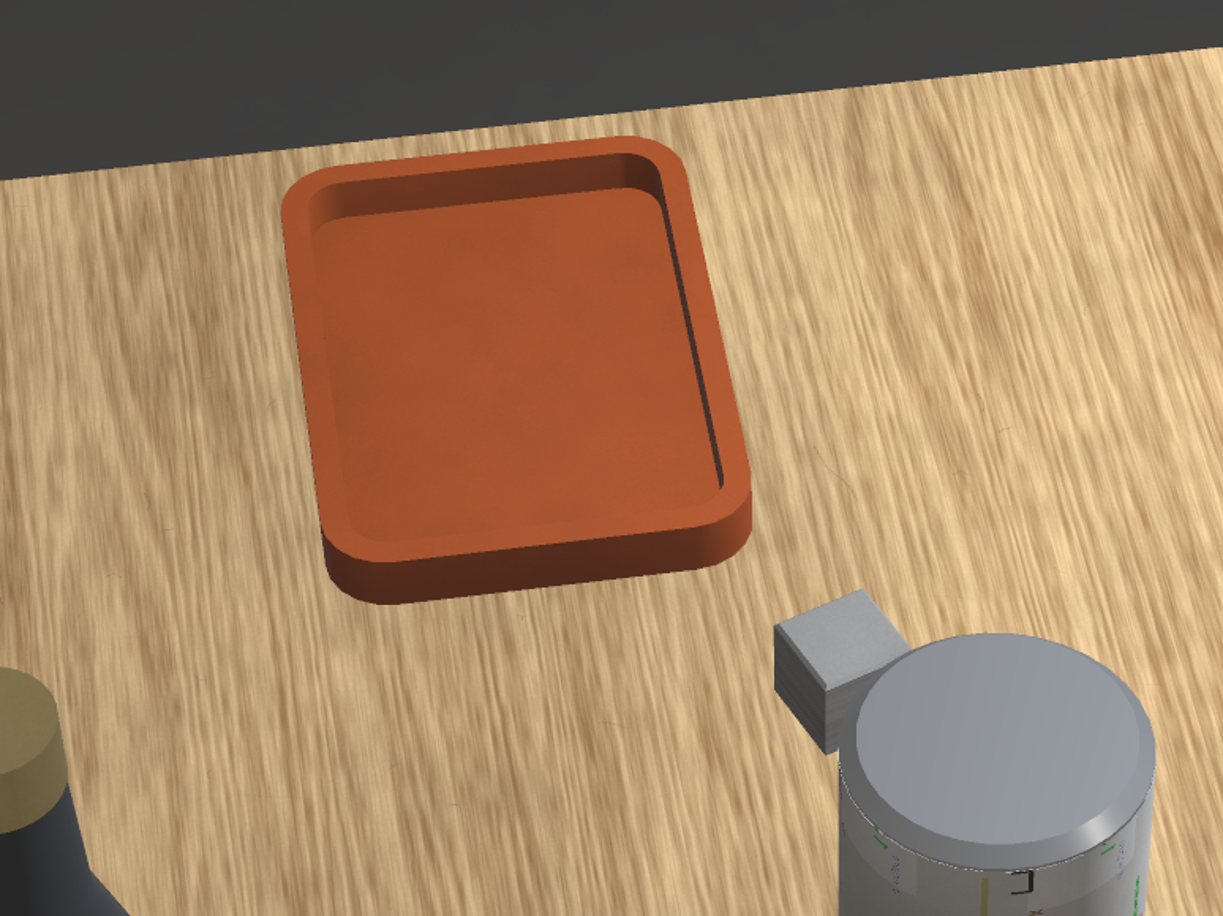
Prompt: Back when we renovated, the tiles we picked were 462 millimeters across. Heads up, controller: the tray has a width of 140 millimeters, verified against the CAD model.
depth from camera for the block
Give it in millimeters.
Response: In camera coordinates, the block has a depth of 1487 millimeters.

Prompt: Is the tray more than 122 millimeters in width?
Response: Yes.

